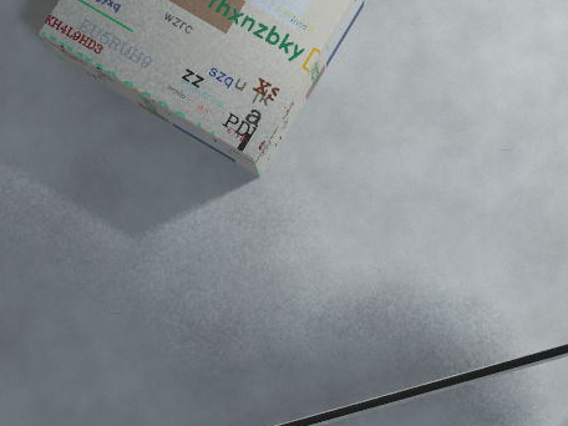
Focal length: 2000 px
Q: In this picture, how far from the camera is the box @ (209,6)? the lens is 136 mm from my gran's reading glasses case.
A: approximately 1066 mm
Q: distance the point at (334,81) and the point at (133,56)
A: approximately 127 mm
